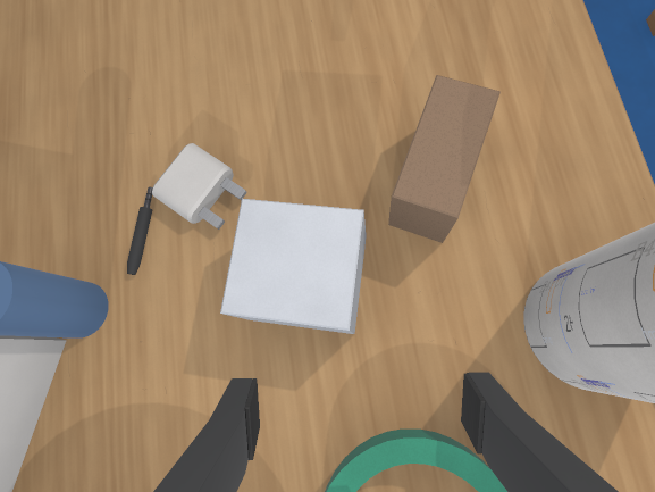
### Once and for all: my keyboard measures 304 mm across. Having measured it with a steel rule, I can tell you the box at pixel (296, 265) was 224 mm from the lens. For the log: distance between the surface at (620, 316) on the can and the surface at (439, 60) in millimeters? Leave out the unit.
219

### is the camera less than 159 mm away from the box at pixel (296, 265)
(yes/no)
No.

